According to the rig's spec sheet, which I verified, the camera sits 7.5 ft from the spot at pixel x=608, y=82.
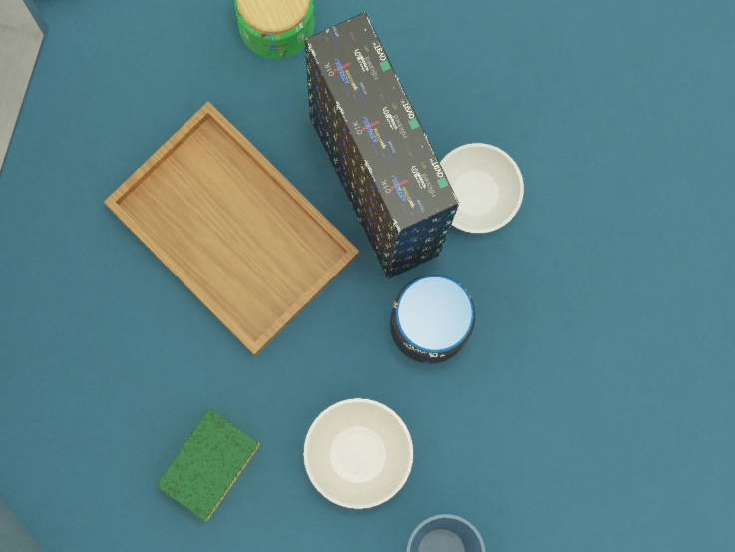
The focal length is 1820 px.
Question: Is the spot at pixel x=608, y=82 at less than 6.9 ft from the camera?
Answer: no

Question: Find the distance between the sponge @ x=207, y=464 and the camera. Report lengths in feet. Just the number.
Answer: 7.1

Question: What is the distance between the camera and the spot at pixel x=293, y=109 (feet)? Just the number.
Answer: 7.5

